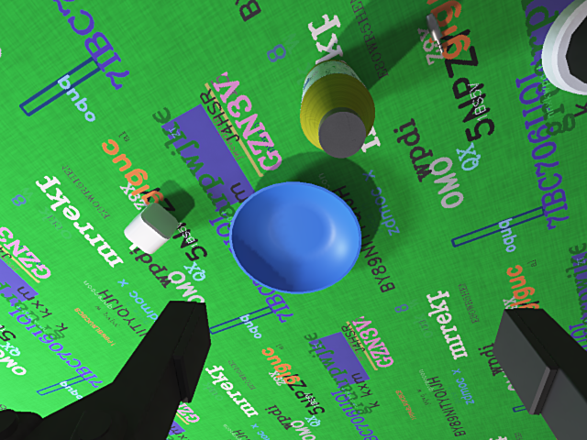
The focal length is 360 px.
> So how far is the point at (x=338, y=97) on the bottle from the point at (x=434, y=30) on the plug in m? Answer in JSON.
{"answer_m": 0.164}
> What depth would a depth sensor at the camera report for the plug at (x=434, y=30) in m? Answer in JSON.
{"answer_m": 0.339}
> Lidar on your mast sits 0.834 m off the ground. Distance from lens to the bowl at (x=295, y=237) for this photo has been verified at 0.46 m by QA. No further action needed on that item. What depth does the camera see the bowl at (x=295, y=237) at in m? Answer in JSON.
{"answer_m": 0.46}
